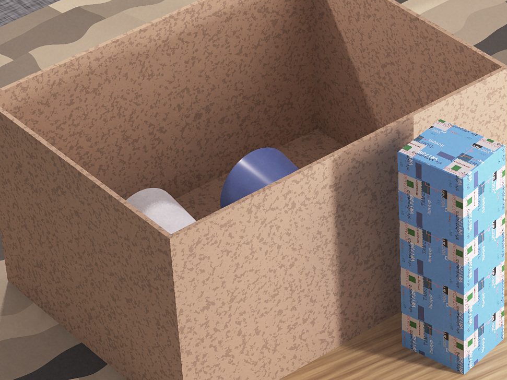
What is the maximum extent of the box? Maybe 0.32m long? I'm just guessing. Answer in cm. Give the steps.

Depth ≈ 216.2 cm
Edge pixels: (451, 123), (451, 368)
Span in the image = 368 − 123 = 245 px
Focal length ≈ 2340 px
Physical span = depth × span in the image ÷ focal length = 216.2 × 245 ÷ 2340 = 22.6 cm
